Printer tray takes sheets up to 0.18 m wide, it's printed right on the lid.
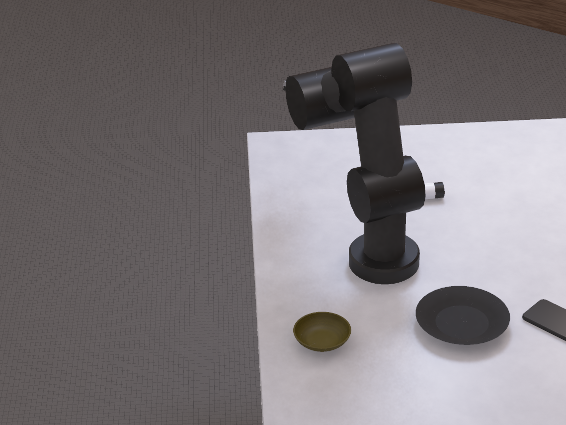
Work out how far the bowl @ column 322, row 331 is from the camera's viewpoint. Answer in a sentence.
Relative to the camera, the bowl @ column 322, row 331 sits at a depth of 2.39 m.
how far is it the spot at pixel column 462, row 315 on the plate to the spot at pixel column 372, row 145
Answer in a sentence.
Taking depth into account, the spot at pixel column 462, row 315 on the plate and the spot at pixel column 372, row 145 are 0.35 m apart.
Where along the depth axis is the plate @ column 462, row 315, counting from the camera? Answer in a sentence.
The distance between the lens and the plate @ column 462, row 315 is 2.42 m.
